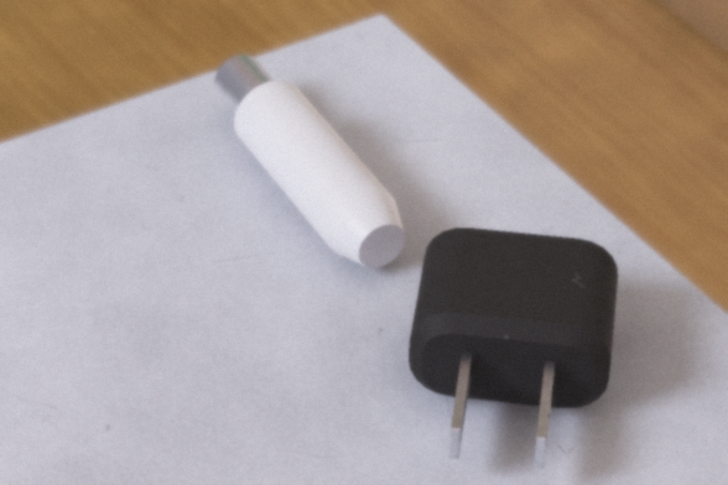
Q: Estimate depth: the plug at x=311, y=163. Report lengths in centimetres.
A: 44.1 centimeters
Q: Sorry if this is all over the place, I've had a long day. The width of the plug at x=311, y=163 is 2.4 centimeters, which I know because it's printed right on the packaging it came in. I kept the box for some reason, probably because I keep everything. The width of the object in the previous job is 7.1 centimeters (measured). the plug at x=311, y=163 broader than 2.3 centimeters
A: Yes
